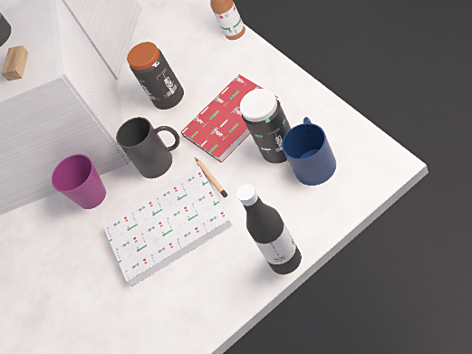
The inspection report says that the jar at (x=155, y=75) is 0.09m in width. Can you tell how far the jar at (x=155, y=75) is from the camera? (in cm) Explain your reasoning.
Actual size ≈ 9.0 cm (from the question)
Edge pixels: (141, 84), (169, 66)
Size in pixels = √((169 - 141)² + (84 - 66)²) = 33 px
Focal length ≈ 830 px
Distance = focal length × actual size / size in pixels = 830 × 9.0 / 33 = 226.4 cm
